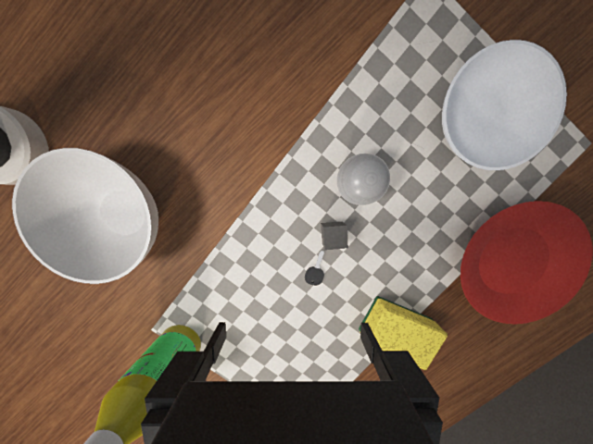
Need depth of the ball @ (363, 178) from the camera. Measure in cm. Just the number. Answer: 20.6
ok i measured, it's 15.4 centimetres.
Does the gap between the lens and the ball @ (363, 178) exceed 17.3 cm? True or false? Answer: False
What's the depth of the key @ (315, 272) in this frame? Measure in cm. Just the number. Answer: 20.8
